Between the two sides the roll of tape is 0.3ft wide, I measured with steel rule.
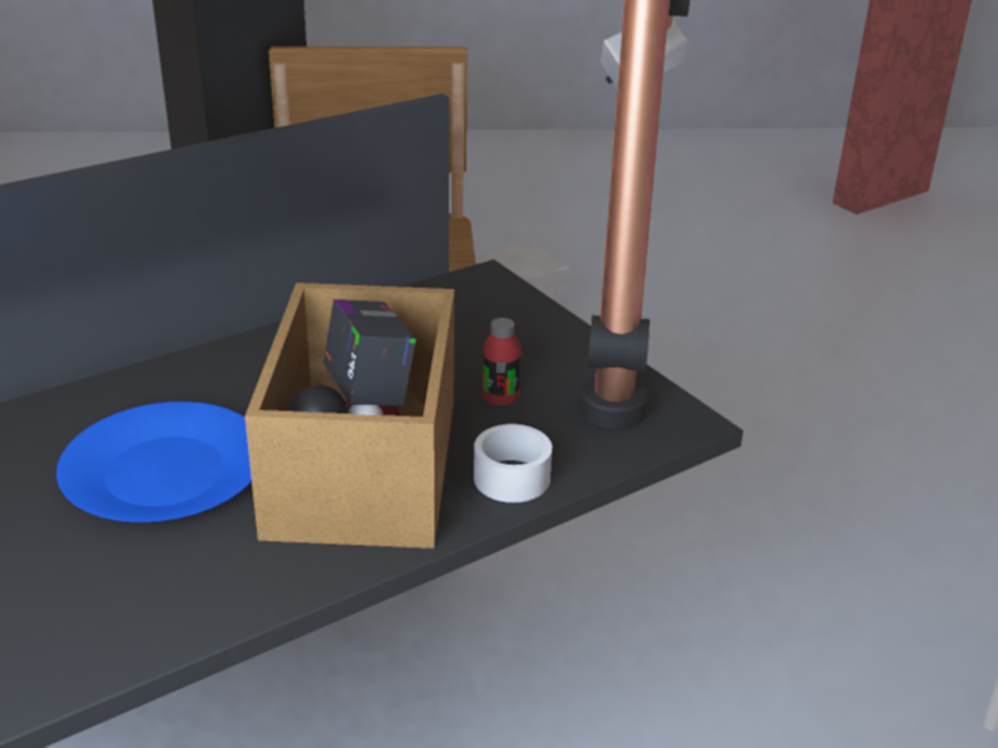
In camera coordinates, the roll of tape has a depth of 4.8ft.
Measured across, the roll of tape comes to 0.3ft.
